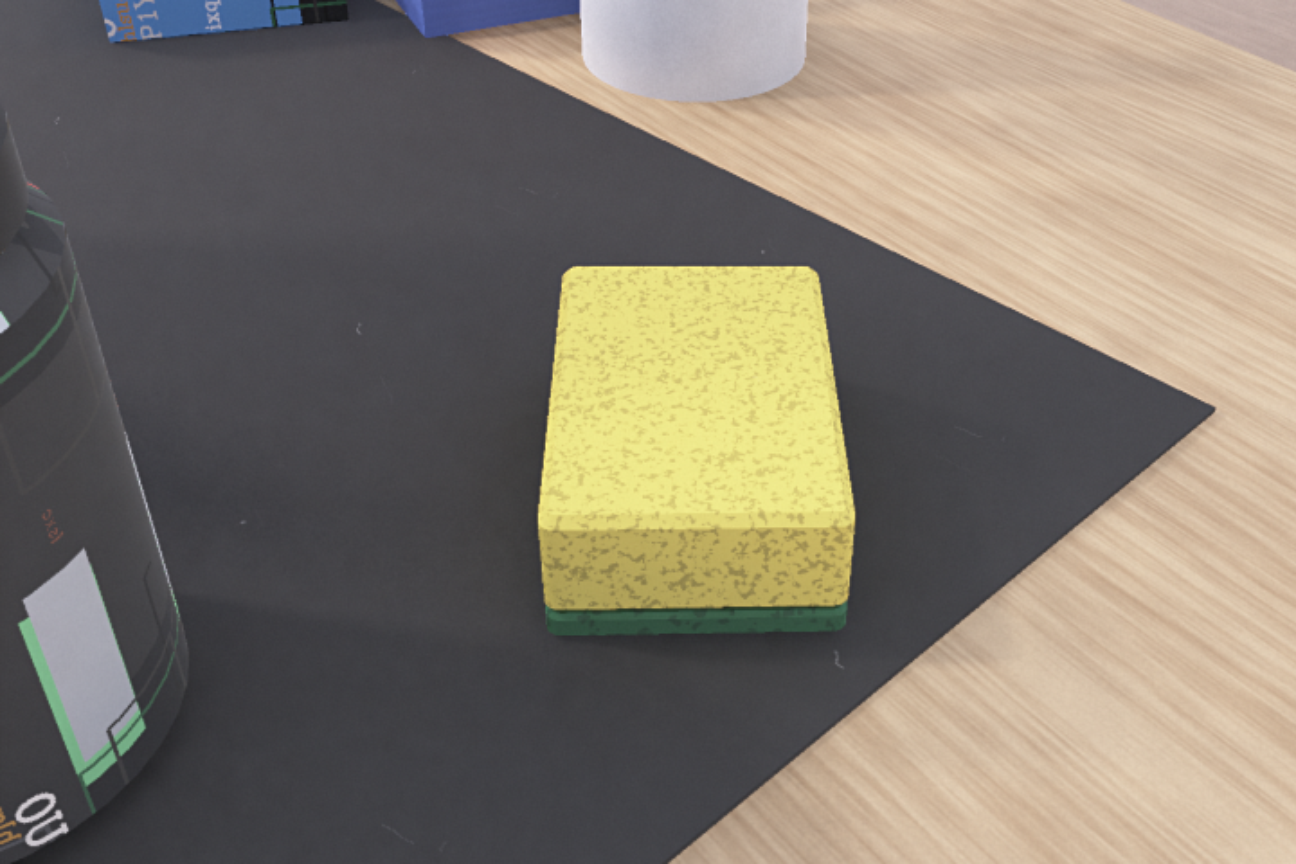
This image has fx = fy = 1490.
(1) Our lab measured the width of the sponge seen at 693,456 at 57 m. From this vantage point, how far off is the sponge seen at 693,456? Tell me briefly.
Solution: 285 millimetres.
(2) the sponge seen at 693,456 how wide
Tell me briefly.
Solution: 57 m can't be right. It looks like about 57 millimetres.
